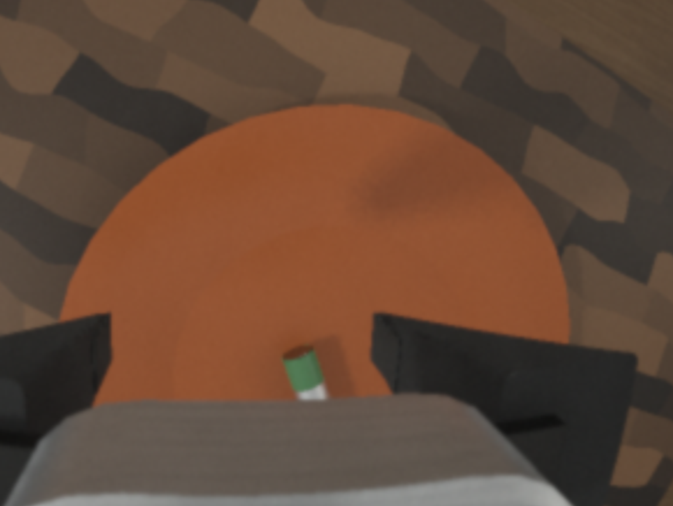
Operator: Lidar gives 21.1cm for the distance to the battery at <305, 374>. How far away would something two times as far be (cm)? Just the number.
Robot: 42.2
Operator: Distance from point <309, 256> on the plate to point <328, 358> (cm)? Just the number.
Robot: 4
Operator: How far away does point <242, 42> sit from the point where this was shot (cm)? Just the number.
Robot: 20.1
